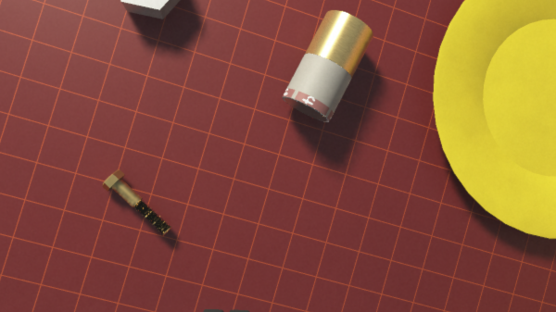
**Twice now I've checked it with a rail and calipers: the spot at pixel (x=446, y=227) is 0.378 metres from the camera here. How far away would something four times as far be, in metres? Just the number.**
1.512

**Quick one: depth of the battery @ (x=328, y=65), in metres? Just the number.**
0.324

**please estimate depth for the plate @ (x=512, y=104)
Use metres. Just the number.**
0.38

